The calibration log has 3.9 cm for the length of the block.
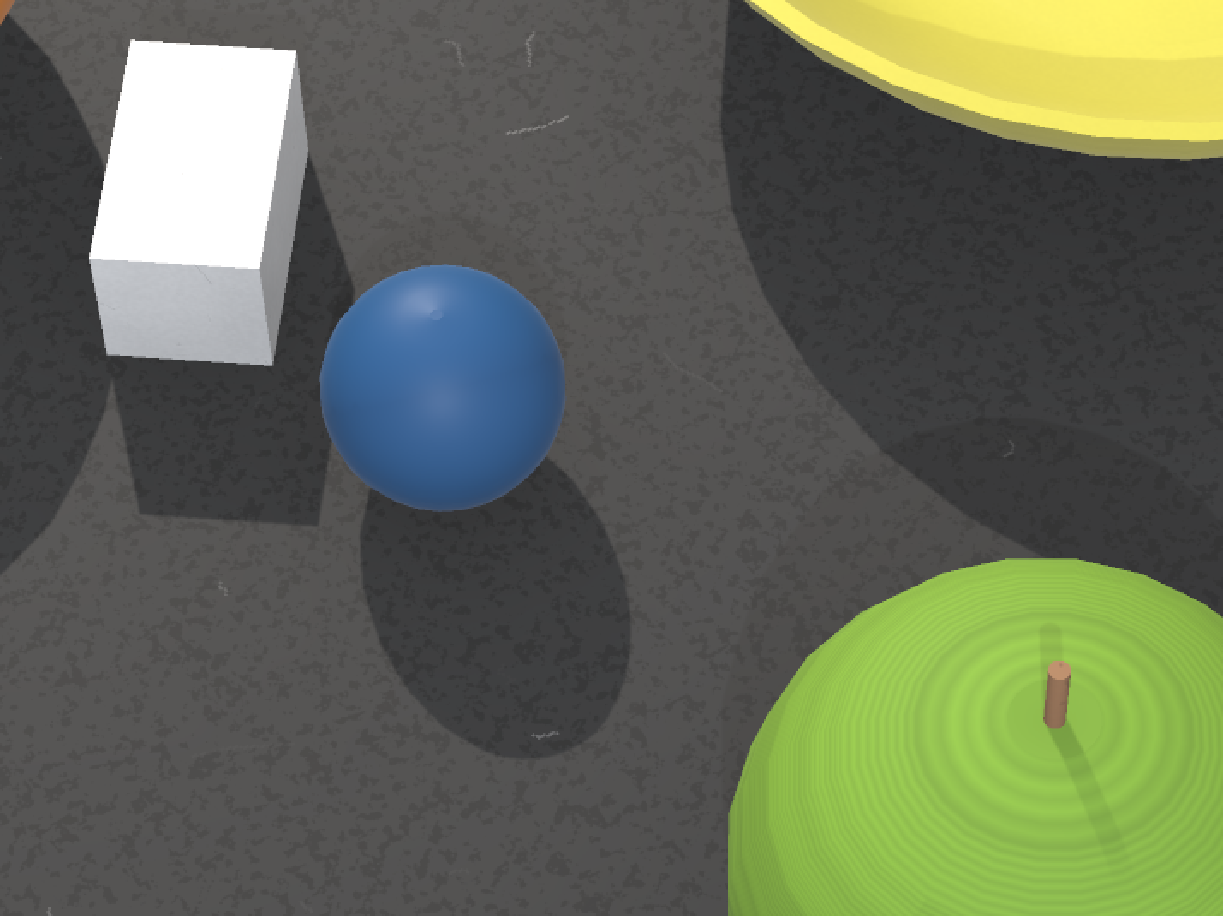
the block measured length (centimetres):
3.9
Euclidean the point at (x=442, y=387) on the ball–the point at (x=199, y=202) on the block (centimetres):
4.5
